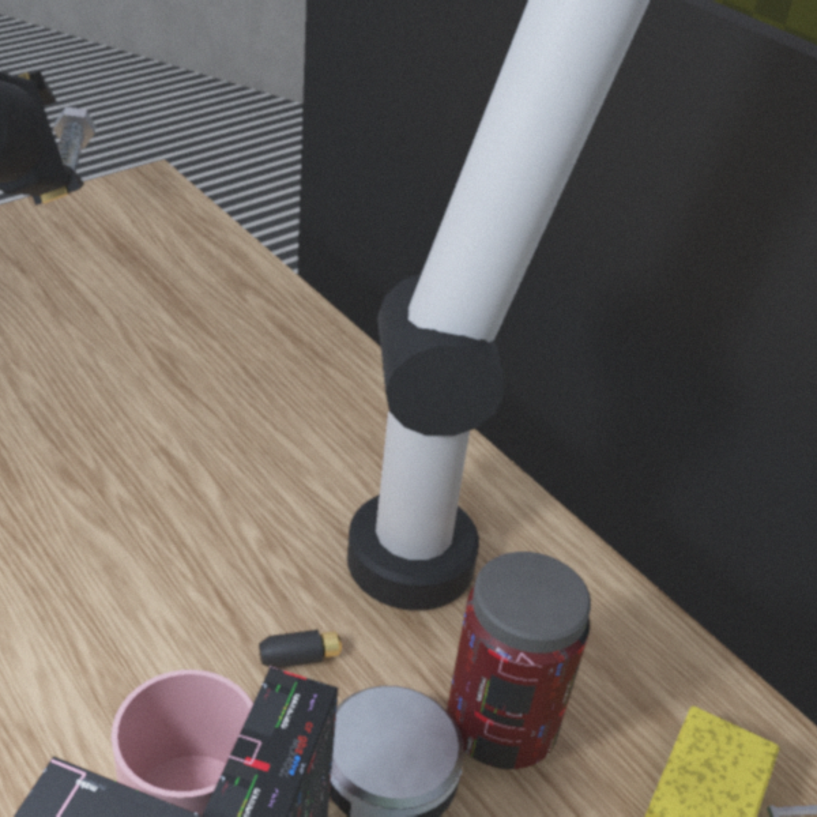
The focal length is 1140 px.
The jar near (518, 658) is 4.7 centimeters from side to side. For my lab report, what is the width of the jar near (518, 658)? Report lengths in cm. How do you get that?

Real span = 4.7 cm (given)
There's nothing to calculate: the width is 4.7 cm.
